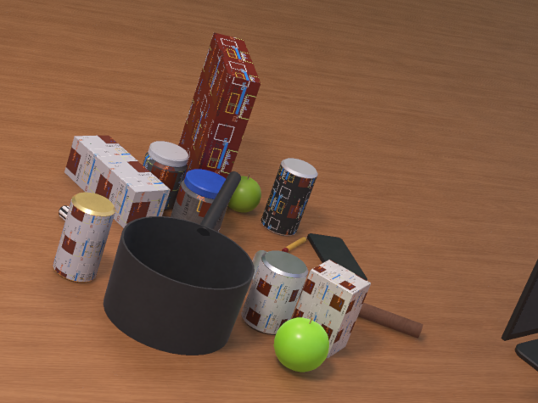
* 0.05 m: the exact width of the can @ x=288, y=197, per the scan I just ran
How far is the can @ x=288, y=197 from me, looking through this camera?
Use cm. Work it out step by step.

Actual size = 5.0 cm (your figure)
Opposite edges: (271, 191), (306, 203)
Size in pixels = sqrt((306 - 271)^2 + (203 - 191)^2) = 37 px
Focal length ≈ 1450 px
Depth = focal length * actual size / size in pixels = 1450 * 5.0 / 37 = 195.9 cm
